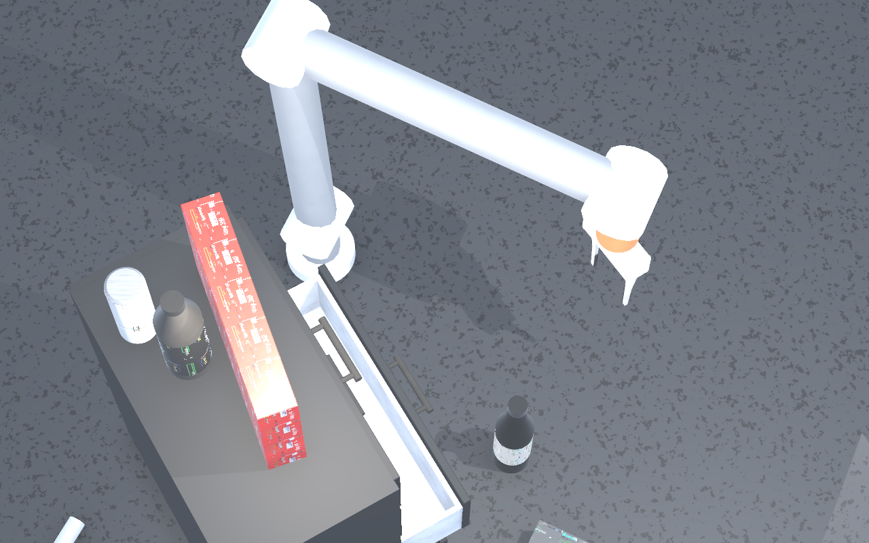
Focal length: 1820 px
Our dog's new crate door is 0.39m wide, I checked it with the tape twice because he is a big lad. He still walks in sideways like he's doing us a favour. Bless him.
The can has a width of 0.05m.
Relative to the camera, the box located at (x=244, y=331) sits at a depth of 2.21m.
